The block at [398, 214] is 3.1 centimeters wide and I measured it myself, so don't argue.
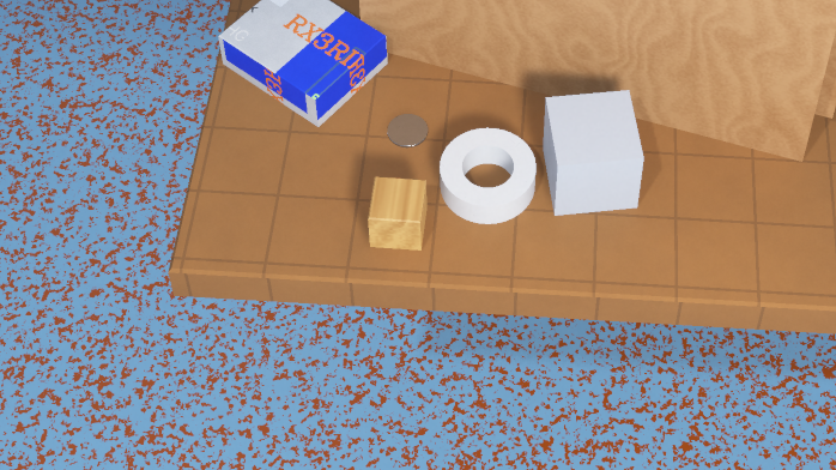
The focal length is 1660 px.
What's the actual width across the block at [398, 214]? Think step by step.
Real size ≈ 3.1 cm (your figure)
Answer: 3.1 cm
